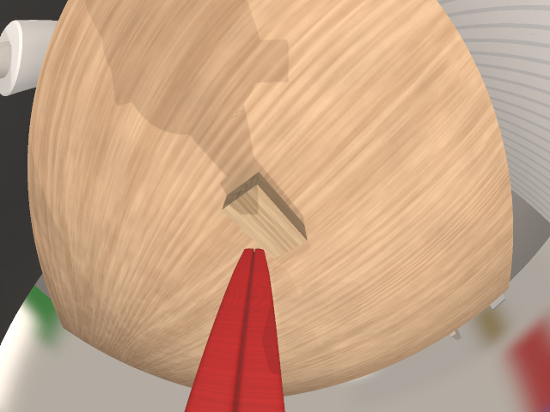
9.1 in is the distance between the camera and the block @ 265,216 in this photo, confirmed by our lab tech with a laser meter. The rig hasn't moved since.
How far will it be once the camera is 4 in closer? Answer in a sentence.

That would be 5.1 in.

